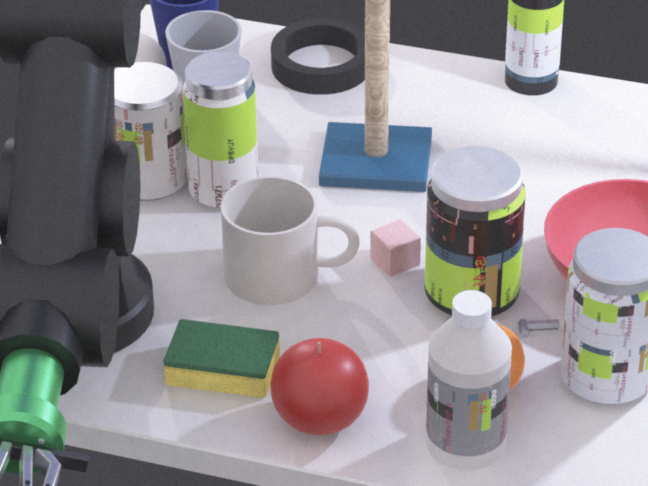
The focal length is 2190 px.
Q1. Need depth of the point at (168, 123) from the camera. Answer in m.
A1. About 2 m

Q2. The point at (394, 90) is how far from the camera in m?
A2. About 2.2 m

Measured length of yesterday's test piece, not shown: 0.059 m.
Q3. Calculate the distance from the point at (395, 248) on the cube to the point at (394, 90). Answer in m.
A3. About 0.3 m

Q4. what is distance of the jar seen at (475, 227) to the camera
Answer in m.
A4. About 1.8 m

